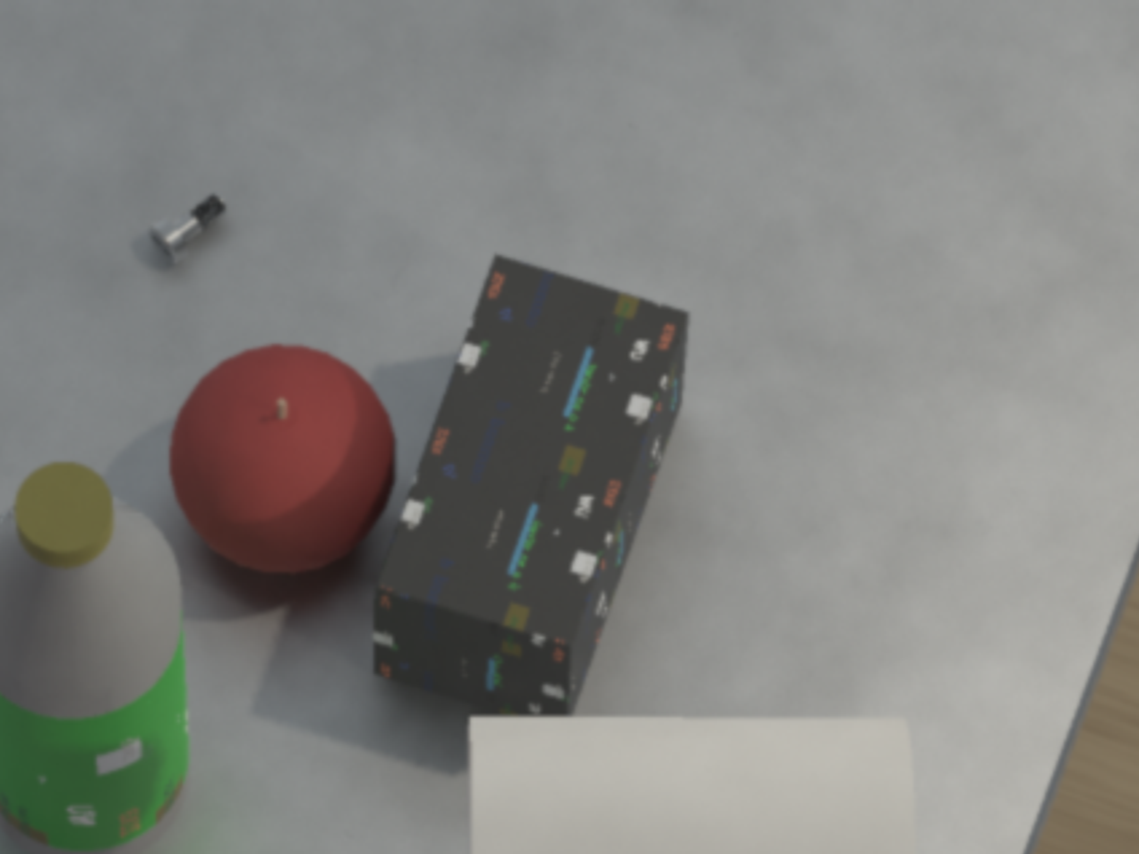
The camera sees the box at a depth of 9 ft.
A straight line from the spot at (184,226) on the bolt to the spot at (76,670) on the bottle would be 0.9 ft long.
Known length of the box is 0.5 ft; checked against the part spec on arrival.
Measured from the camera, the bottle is 9.1 ft away.
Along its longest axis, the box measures 0.5 ft.
